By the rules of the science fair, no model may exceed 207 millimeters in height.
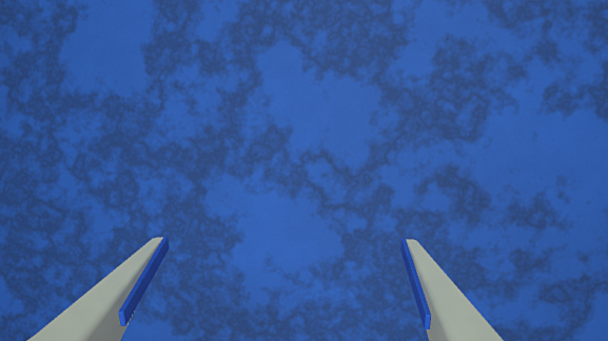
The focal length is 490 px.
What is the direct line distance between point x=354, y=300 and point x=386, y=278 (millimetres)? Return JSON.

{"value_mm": 20}

